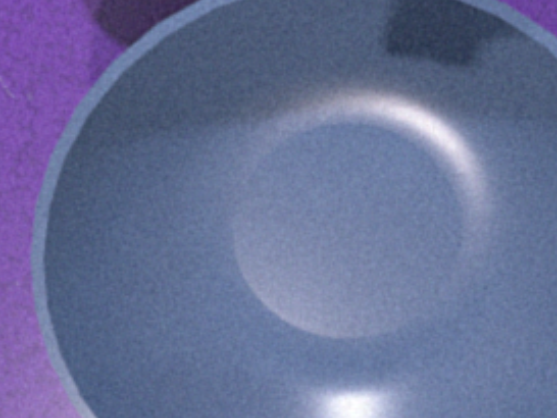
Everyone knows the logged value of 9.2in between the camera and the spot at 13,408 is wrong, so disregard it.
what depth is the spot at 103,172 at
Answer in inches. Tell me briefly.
Estimated at 9in.
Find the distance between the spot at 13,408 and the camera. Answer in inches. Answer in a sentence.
The spot at 13,408 sits about 11.2in away.
